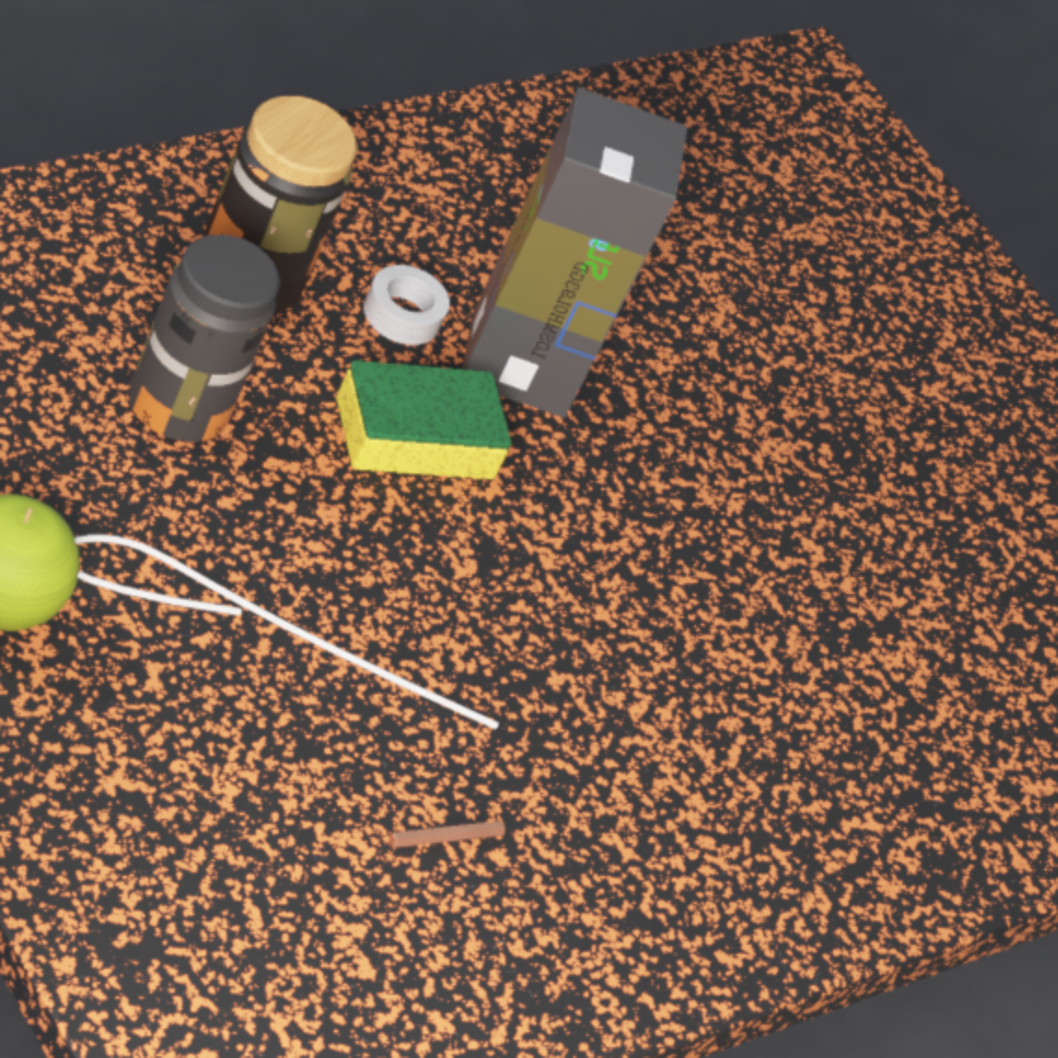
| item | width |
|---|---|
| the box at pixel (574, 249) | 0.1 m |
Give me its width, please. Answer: 0.1 m
